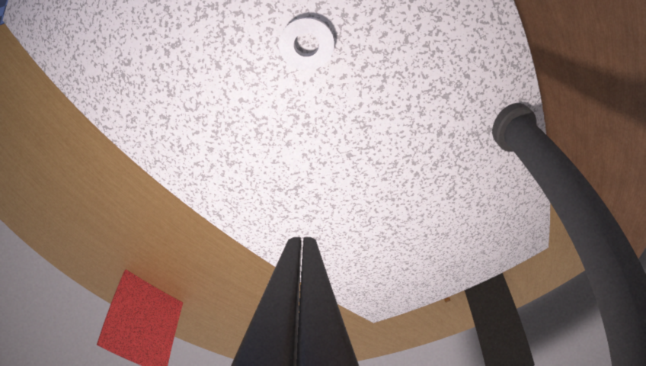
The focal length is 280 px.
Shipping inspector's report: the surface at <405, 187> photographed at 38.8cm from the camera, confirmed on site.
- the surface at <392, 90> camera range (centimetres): 29.3
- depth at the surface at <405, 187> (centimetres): 38.8
